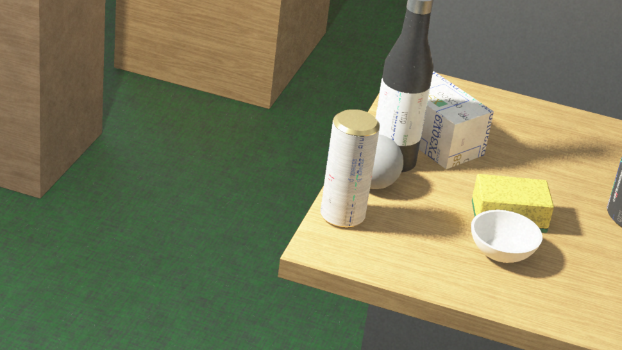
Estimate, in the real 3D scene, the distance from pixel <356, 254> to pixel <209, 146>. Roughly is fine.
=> 1.9 m
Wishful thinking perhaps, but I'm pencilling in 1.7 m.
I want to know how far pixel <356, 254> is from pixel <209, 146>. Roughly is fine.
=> 1.9 m
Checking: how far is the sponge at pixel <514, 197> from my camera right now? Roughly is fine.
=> 1.5 m
